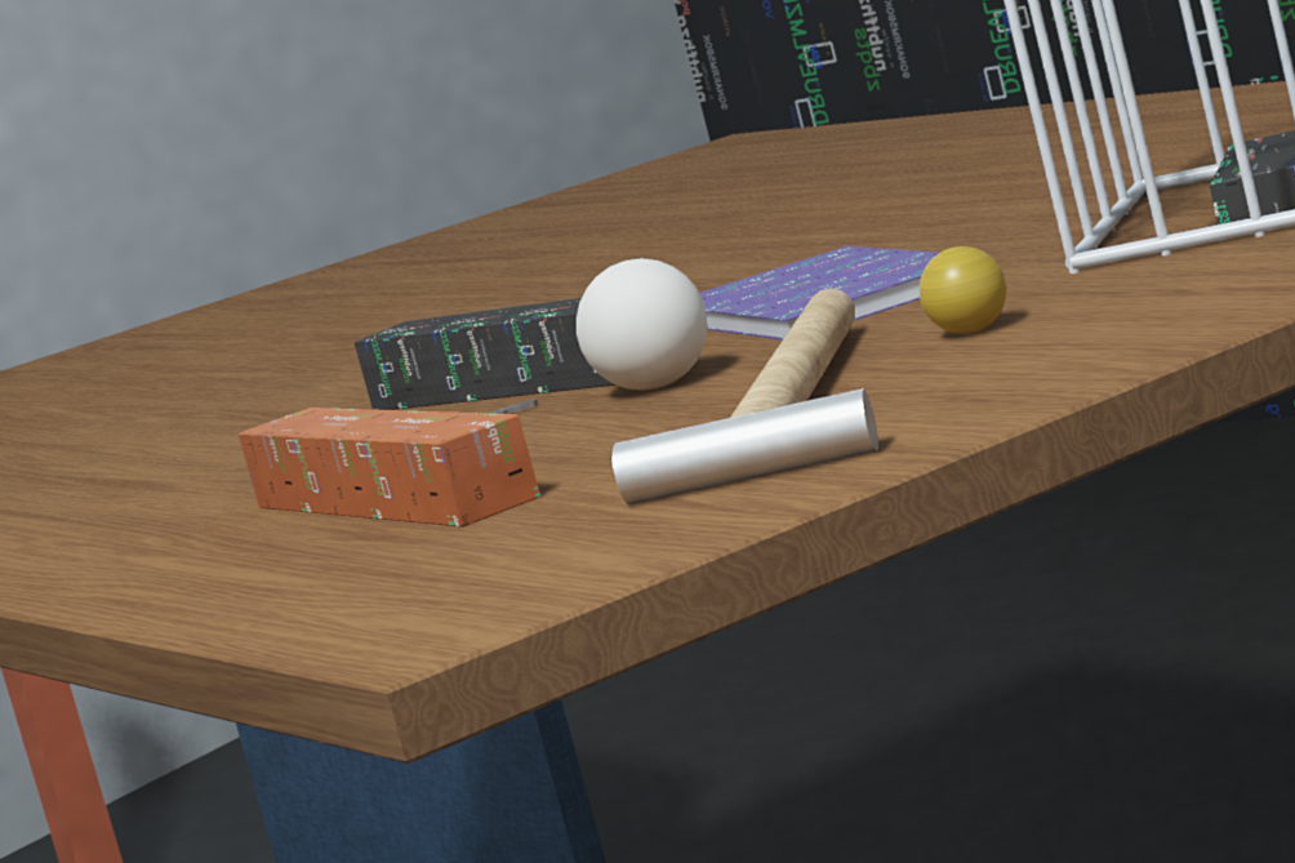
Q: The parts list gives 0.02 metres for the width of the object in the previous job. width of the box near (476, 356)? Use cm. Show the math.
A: Distance ≈ 175.0 cm
Endpoints: (478, 311), (489, 398)
Size in pixels = √((489 − 478)² + (398 − 311)²) = 88 px
Focal length ≈ 3240 px
Real size = distance × size in pixels / focal length = 175.0 × 88 / 3240 = 4.8 cm
